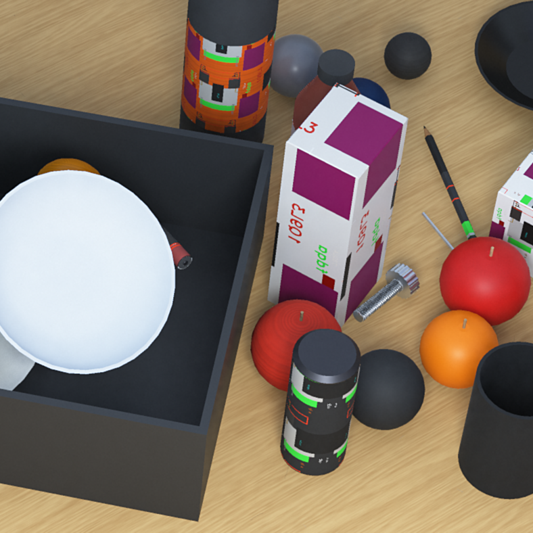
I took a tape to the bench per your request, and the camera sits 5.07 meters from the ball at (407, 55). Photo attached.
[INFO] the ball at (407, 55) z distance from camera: 5.07 meters.
